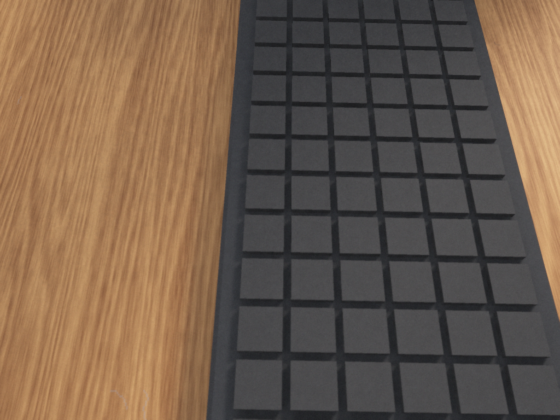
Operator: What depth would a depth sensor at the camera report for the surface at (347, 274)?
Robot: 7.1 in
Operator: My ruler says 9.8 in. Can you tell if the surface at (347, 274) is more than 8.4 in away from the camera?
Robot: Yes
